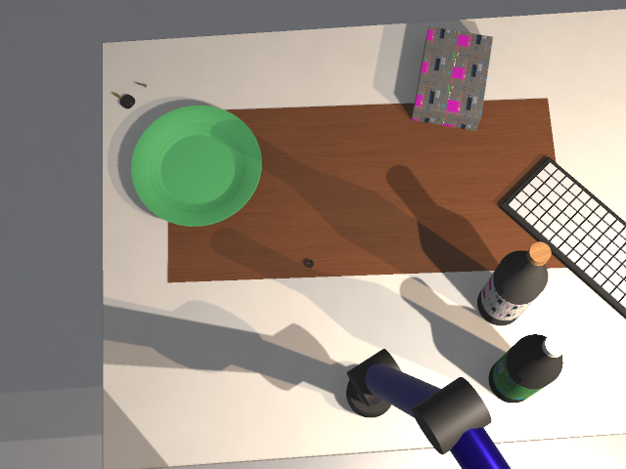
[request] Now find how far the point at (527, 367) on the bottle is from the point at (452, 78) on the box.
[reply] It comes to 56.7 cm.
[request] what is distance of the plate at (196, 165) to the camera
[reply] 164.6 cm, roughly.
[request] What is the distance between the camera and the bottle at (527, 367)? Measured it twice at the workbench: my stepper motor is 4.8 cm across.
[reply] The bottle at (527, 367) sits about 132.5 cm away.
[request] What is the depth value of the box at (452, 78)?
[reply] I'd say 164.1 cm.
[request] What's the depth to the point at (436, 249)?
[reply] Roughly 160.1 cm from the viewpoint.
